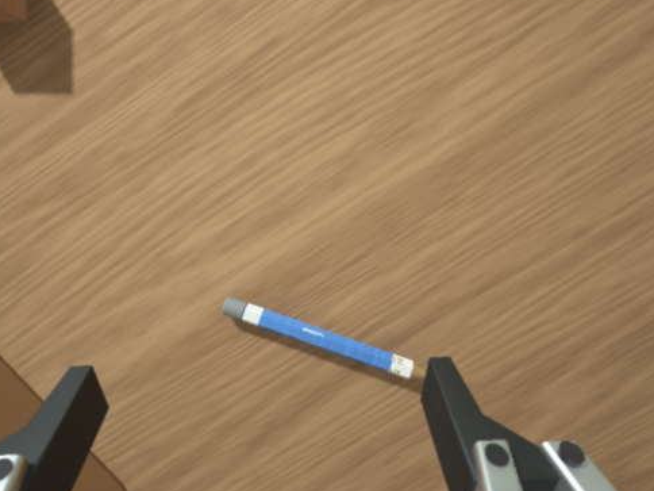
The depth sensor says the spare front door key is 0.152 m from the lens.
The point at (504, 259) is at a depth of 0.234 m.
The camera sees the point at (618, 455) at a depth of 0.244 m.
